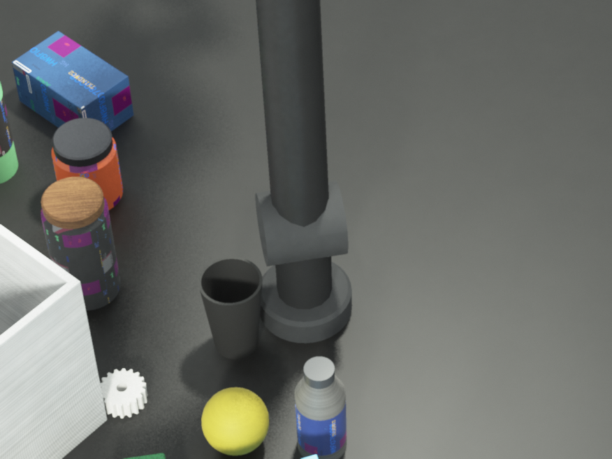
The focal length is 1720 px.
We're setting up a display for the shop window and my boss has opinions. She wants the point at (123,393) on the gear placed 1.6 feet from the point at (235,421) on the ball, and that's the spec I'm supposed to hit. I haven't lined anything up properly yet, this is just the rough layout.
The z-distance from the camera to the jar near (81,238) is 5.9 feet.
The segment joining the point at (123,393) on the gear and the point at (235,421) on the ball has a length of 0.5 feet.
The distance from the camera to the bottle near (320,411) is 5.5 feet.
